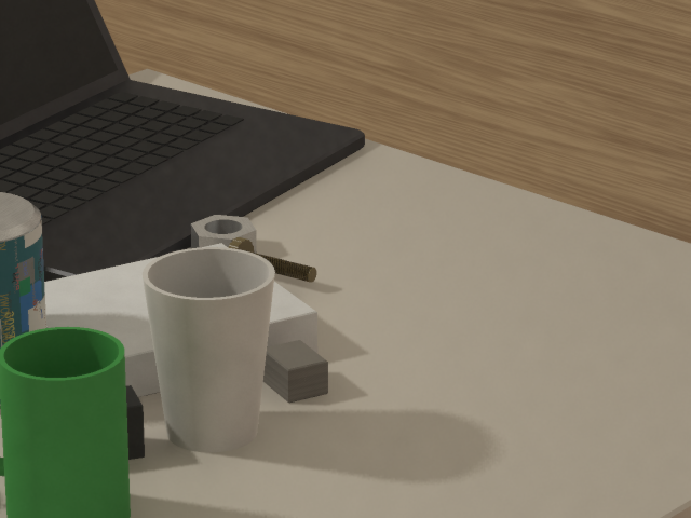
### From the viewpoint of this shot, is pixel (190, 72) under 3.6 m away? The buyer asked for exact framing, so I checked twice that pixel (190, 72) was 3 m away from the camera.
Yes

